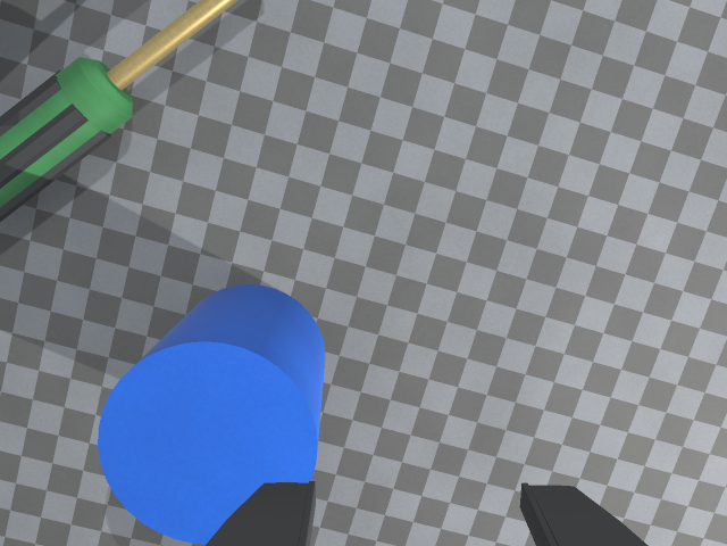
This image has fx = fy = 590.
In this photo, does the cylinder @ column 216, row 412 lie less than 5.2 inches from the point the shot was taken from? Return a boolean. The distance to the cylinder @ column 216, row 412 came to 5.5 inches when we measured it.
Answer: False
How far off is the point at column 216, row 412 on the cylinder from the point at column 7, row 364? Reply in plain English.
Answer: Taking depth into account, the point at column 216, row 412 on the cylinder and the point at column 7, row 364 are 4.3 inches apart.
